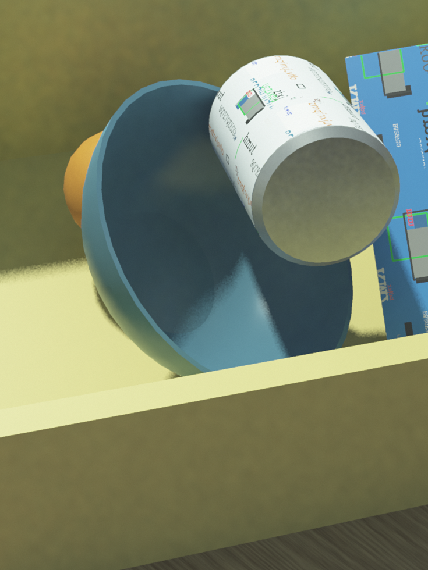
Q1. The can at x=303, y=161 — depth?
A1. About 619 mm

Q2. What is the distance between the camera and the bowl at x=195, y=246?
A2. About 744 mm

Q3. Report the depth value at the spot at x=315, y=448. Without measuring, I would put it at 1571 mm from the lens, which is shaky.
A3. About 641 mm

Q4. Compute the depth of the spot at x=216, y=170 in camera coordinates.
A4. About 748 mm

